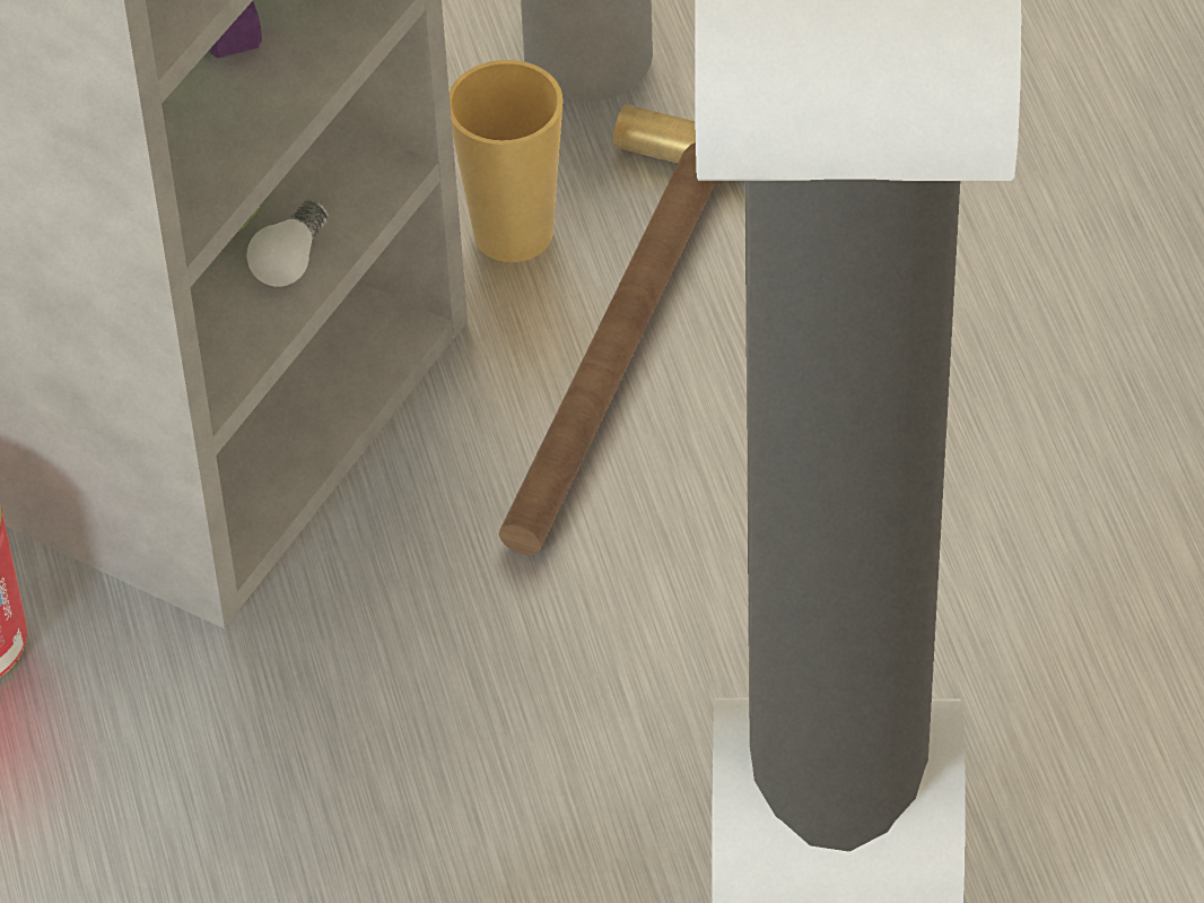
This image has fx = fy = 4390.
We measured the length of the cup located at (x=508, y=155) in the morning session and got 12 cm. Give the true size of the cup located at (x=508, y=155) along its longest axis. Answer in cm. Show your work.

Physical size: about 12.0 cm (your figure)
No estimate is needed, so the answer is 12.0 cm.
